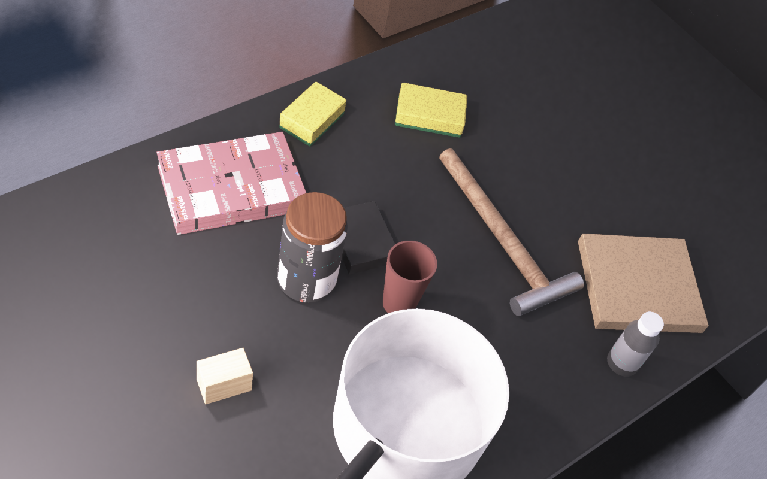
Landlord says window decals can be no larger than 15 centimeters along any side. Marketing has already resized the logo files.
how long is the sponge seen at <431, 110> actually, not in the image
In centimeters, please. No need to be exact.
11 centimeters.
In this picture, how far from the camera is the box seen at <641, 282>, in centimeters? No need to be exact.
138 centimeters.
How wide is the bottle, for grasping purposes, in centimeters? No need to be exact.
4 centimeters.
